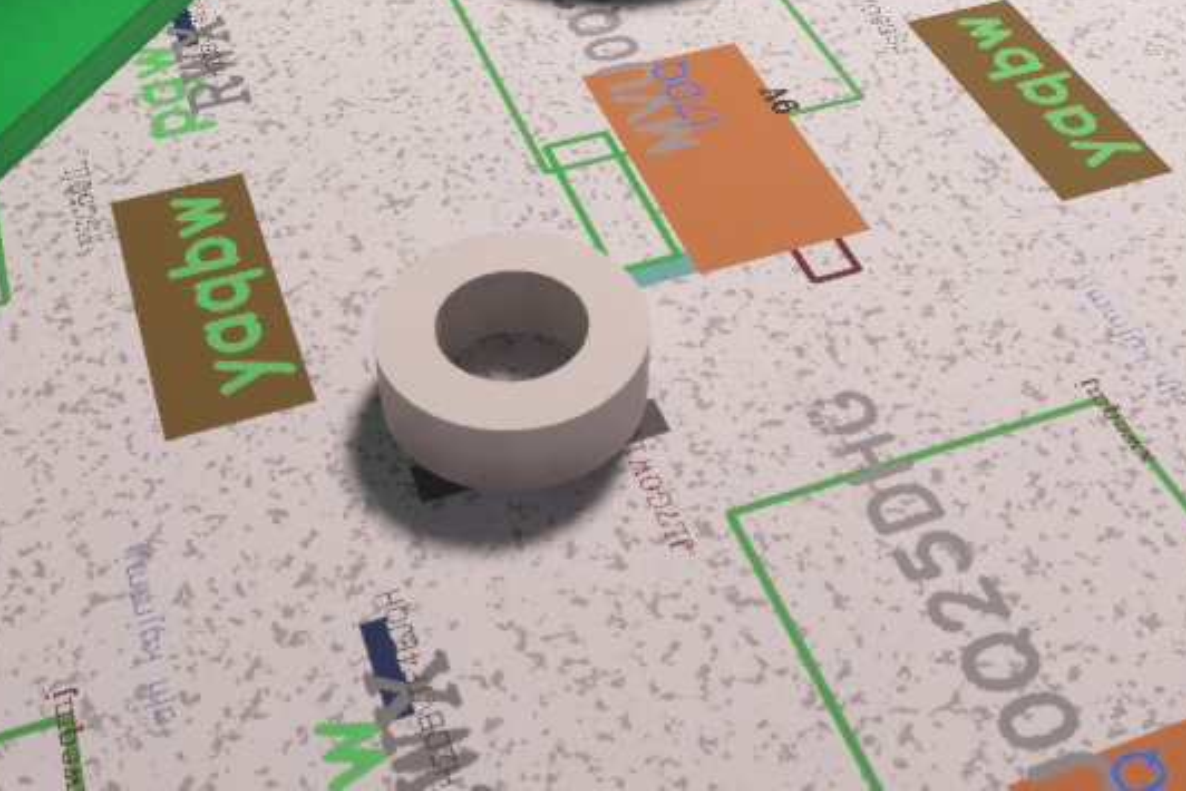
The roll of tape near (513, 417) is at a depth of 31.2 cm.
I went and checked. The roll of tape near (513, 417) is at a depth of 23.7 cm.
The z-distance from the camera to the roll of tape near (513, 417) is 23.7 cm.
